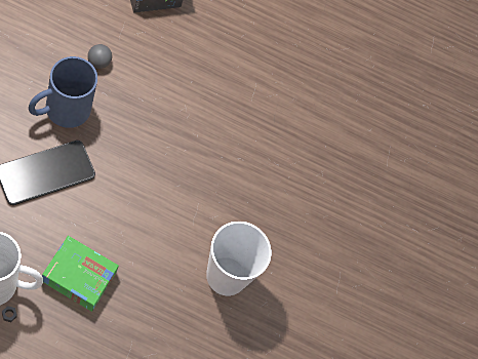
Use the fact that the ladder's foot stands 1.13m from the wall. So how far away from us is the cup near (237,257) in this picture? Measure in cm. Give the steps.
Real span: about 11.1 cm
Edges: (208, 282), (259, 231)
Span in pixels = sqrt((259 - 208)^2 + (282 - 231)^2) = 72 px
Focal length: about 1240 px
Depth = focal length * real span / span in pixels = 1240 * 11.1 / 72 = 191.2 cm
